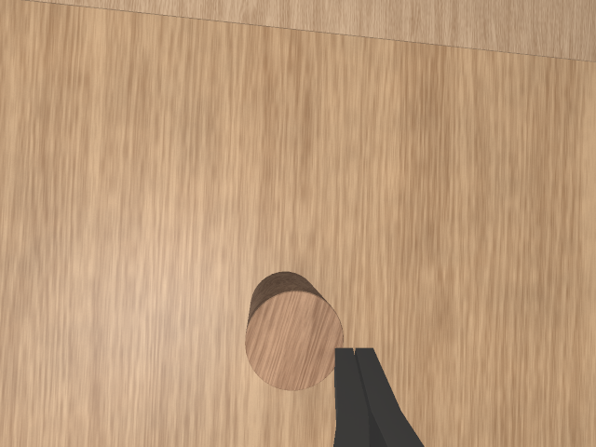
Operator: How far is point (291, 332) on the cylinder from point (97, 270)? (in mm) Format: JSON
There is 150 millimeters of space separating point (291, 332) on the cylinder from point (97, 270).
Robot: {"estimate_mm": 150}
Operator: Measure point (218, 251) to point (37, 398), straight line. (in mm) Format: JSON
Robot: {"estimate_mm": 153}
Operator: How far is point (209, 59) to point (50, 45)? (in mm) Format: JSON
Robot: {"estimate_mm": 107}
